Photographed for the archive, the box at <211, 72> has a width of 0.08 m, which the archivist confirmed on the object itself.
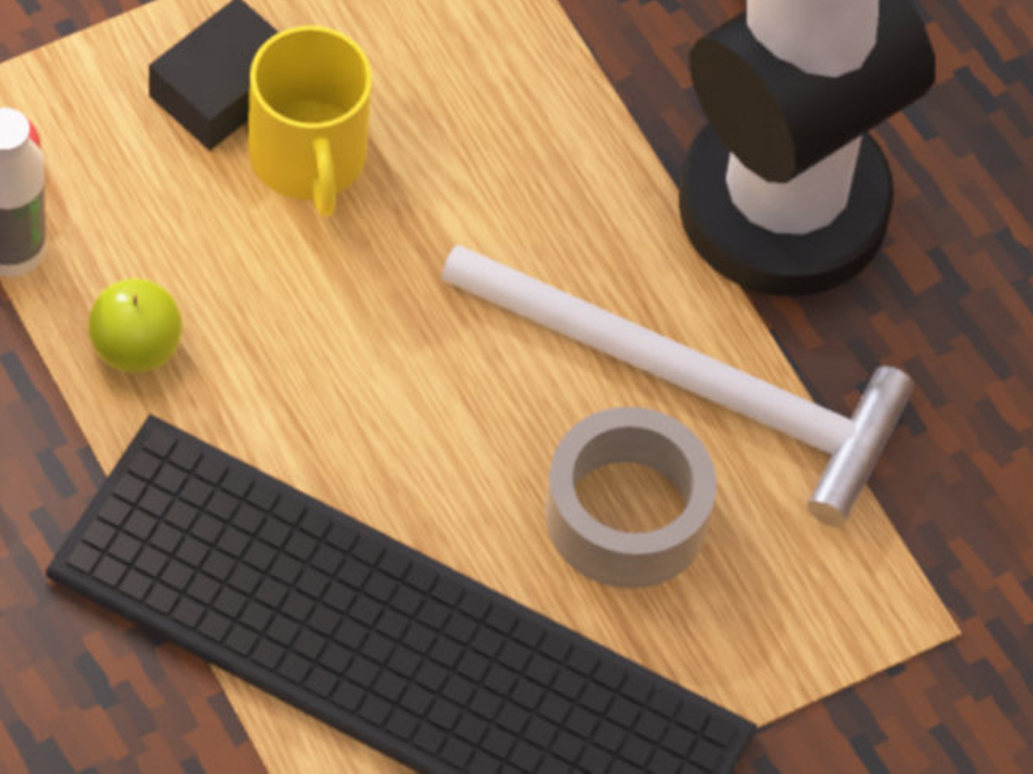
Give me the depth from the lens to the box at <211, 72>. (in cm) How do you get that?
Physical size ≈ 8.0 cm, as given
Edges: (171, 114), (276, 30)
Size in the image = sqrt((276 - 171)^2 + (114 - 30)^2) = 134 px
Focal length ≈ 4990 px
Distance = focal length * physical size / size in the image = 4990 * 8.0 / 134 = 297.9 cm
